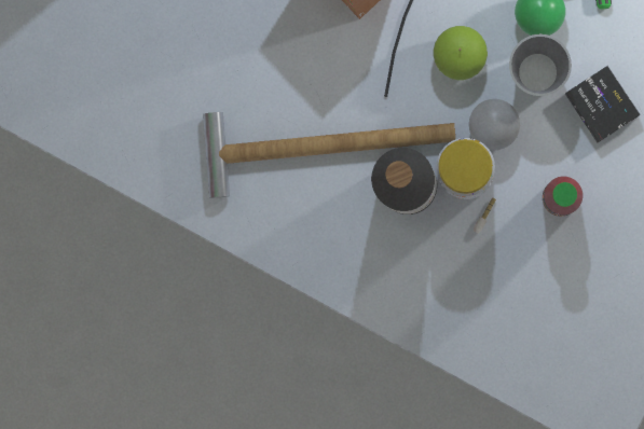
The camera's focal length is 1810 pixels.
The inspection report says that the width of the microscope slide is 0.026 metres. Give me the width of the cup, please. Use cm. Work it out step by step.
Depth ≈ 233.4 cm
Edge pixels: (509, 65), (571, 65)
Size in the image = 571 − 509 = 62 px
Physical size = depth × size in the image ÷ focal length = 233.4 × 62 ÷ 1810 = 8.0 cm
